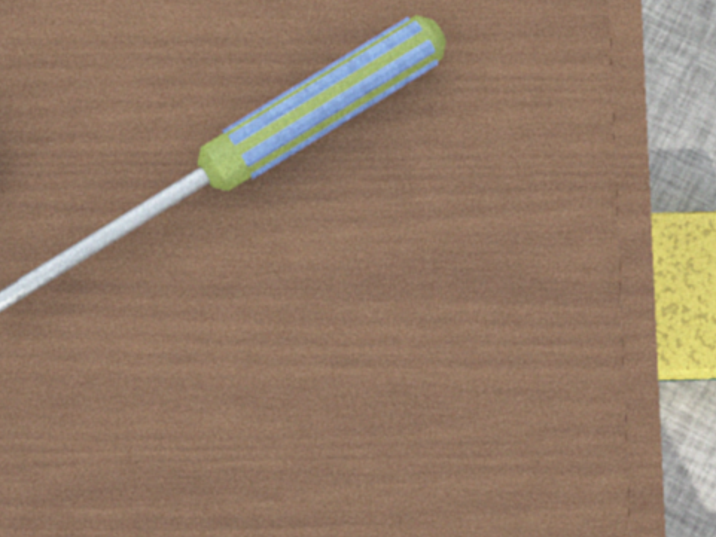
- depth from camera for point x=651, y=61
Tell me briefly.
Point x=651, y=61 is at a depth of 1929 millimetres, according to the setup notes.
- 1929 millimetres, as you mentioned.
